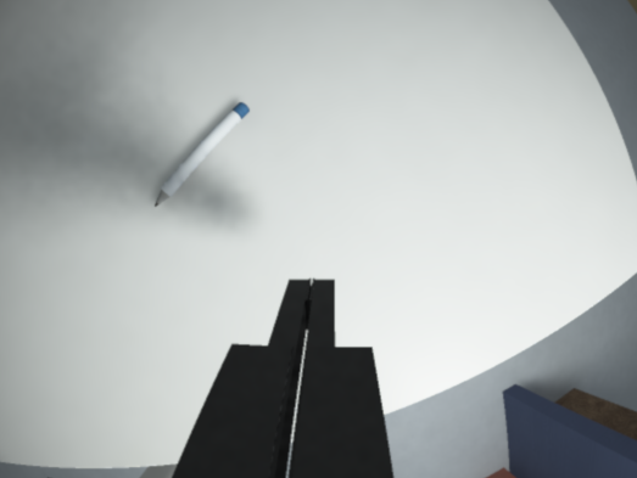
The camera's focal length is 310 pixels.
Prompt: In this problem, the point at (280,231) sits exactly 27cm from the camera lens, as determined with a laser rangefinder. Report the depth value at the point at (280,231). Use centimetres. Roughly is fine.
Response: 27cm

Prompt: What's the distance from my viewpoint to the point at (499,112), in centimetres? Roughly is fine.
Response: approximately 30cm

